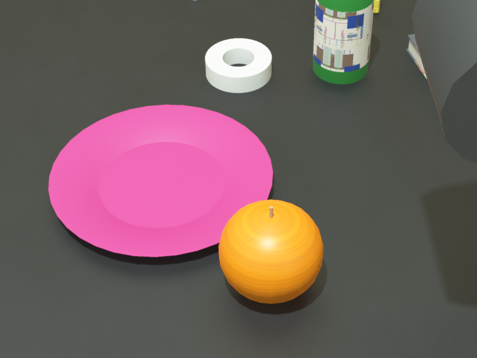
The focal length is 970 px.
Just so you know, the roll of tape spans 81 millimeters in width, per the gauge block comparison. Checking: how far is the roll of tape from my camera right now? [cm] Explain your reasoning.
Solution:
Actual size = 8.1 cm, as given
Opposite edges: (205, 65), (271, 65)
Size in pixels = 271 - 205 = 66 px
Distance from the camera = focal length × actual size / size in pixels = 970 × 8.1 / 66 = 119.0 cm
